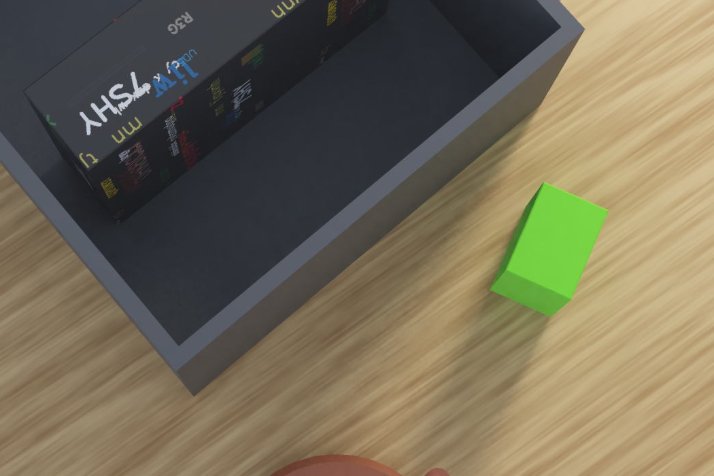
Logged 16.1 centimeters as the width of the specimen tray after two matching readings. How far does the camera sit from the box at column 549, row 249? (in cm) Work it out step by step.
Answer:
Physical span: about 4.8 cm
Opposite edges: (513, 234), (585, 265)
Apparent span = sqrt((585 - 513)^2 + (265 - 234)^2) = 78 px
Focal length: about 1660 px
Depth = focal length * physical span / apparent span = 1660 * 4.8 / 78 = 102.2 cm
